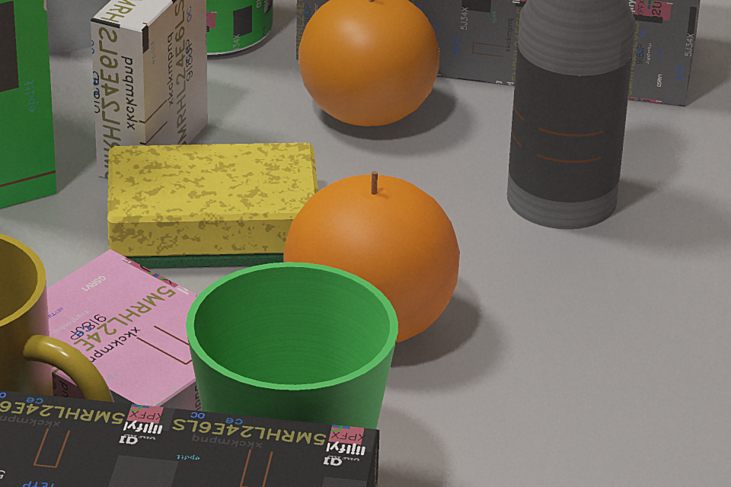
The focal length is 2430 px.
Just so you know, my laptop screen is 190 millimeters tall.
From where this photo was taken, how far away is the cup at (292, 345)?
Seen from the camera, the cup at (292, 345) lies at a depth of 954 millimeters.
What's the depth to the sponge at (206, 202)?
The distance between the lens and the sponge at (206, 202) is 1074 millimeters.
